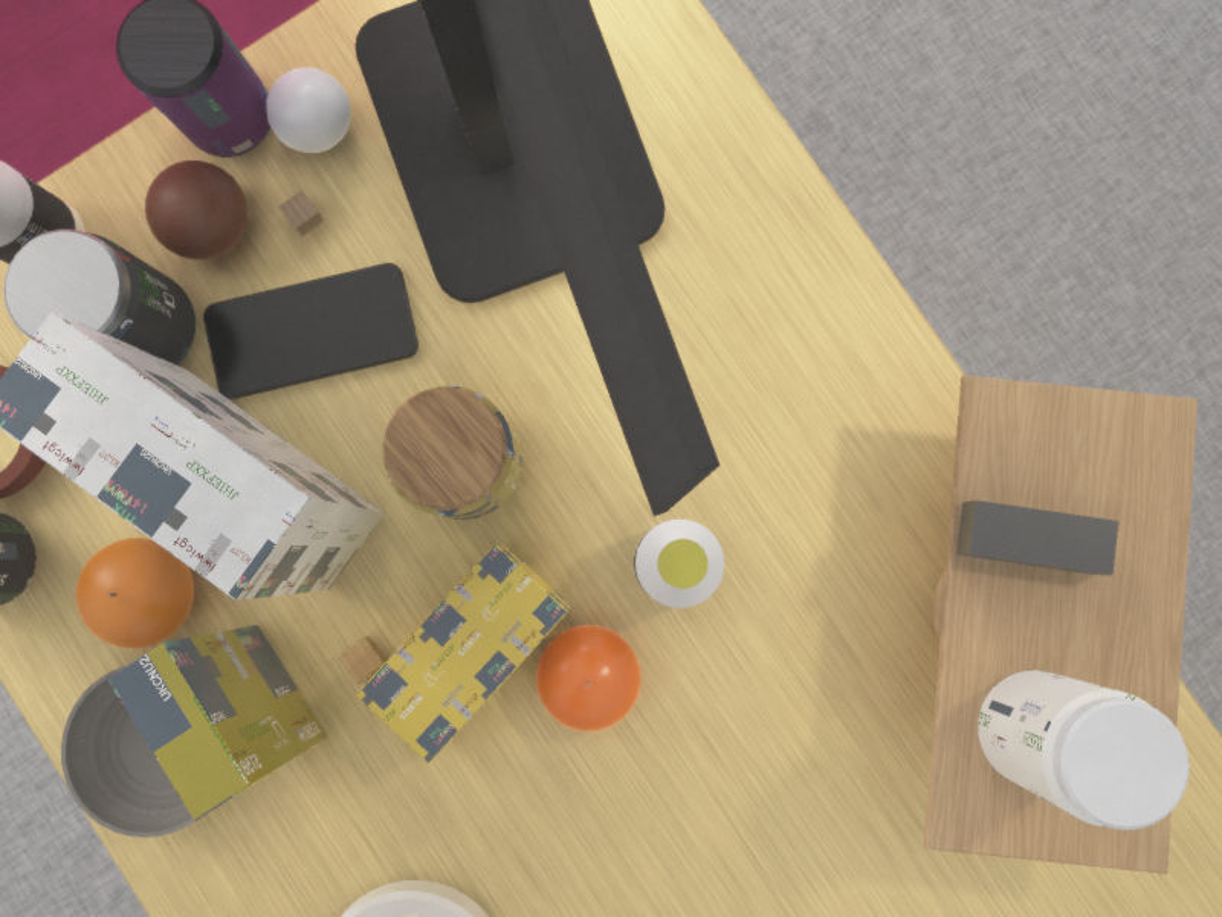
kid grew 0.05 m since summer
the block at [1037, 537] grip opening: 0.031 m
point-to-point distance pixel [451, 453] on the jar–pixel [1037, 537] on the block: 0.352 m
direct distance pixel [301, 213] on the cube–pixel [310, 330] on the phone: 0.081 m
